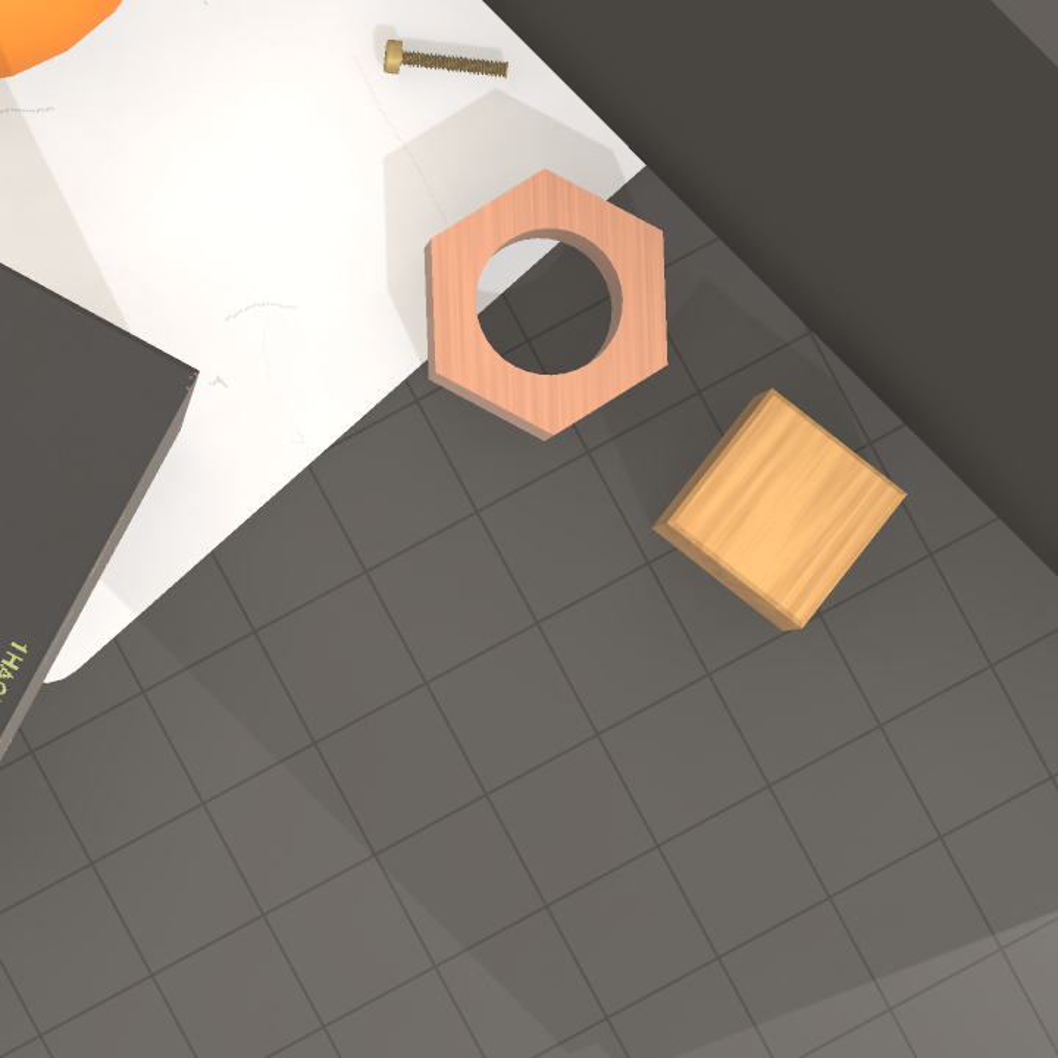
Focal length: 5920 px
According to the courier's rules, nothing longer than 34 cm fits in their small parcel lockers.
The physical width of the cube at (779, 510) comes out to 3 cm.
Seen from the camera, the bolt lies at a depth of 99.9 cm.
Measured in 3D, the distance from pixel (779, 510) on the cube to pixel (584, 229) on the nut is 5.7 cm.
